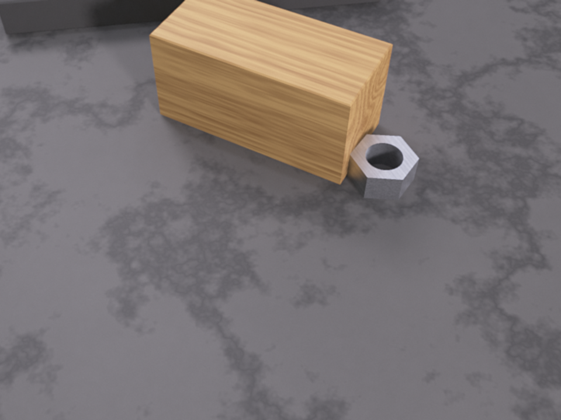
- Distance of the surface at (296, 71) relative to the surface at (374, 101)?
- 43 millimeters.
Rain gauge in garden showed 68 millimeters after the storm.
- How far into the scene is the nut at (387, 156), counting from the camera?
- 322 millimeters.
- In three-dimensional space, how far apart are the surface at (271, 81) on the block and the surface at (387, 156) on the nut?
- 66 millimeters.
